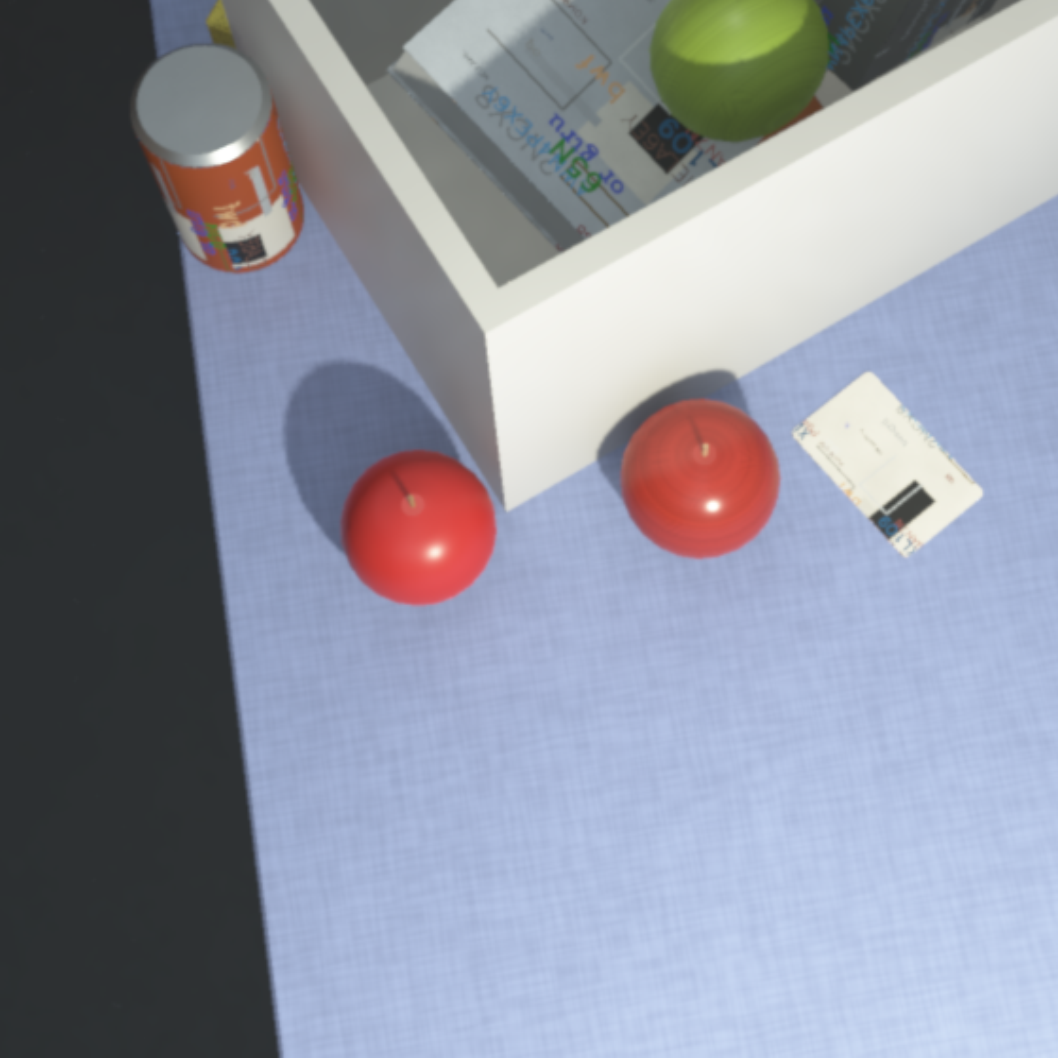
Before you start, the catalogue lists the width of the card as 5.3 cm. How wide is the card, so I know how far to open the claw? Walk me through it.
True span = 5.3 cm (your figure)
Answer: 5.3 cm
